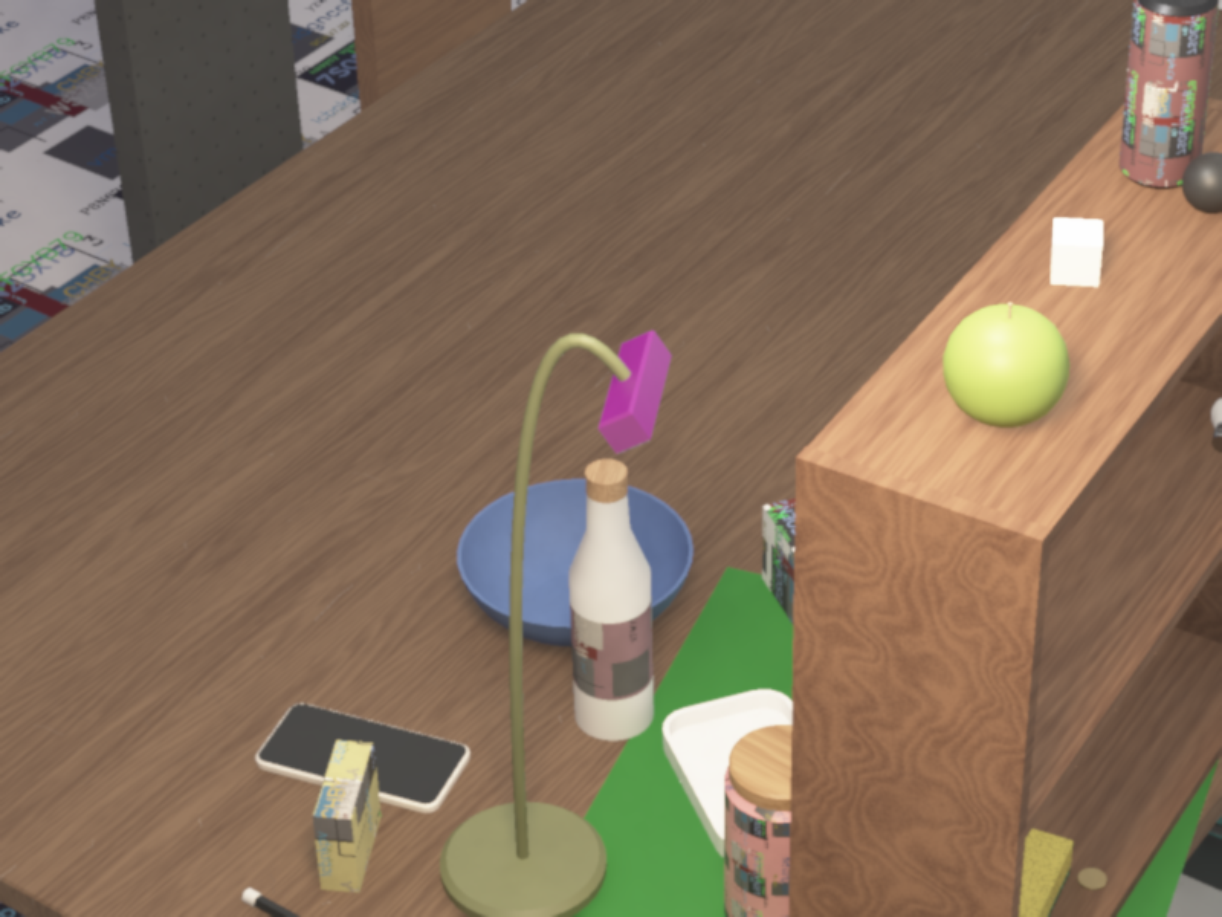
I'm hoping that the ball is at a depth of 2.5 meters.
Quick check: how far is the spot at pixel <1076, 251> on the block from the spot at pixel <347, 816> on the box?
approx. 0.64 meters
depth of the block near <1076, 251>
approx. 1.8 meters
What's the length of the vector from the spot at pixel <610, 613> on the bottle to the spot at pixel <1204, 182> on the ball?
approx. 0.54 meters
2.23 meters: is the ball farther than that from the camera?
no
